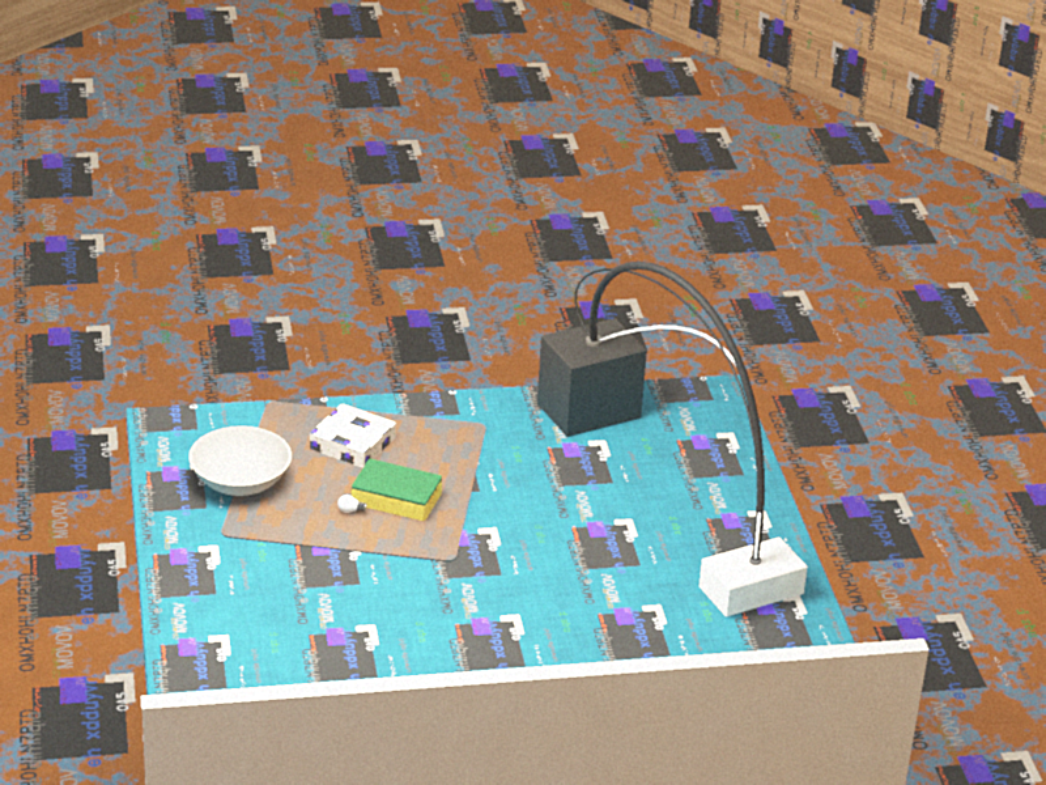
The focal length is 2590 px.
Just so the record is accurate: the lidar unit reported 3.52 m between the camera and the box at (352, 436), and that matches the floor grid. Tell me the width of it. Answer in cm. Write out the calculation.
Depth = 352.0 cm (given)
Endpoints: (319, 424), (384, 447)
Span in pixels = √((384 - 319)² + (447 - 424)²) = 69 px
True span = depth · span in pixels / focal length = 352.0 · 69 / 2590 = 9.4 cm
